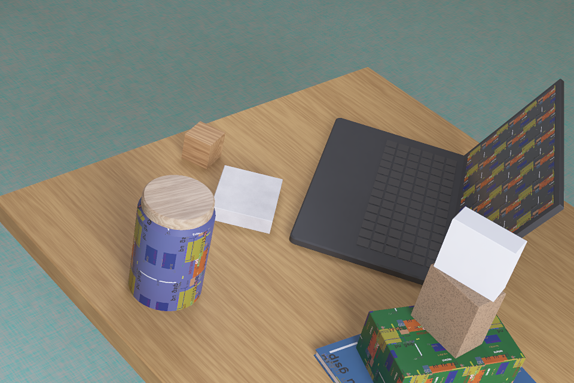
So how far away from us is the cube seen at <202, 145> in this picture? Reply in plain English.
The camera is 1249 millimetres from the cube seen at <202, 145>.
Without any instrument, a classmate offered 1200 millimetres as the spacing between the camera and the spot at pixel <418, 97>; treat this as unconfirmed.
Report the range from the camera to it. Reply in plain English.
It's 2755 millimetres away.
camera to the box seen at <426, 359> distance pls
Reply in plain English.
Looks like 966 millimetres.
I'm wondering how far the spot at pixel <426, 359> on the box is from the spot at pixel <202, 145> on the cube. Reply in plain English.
approx 458 millimetres
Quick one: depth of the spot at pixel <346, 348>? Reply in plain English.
Depth: 1042 millimetres.
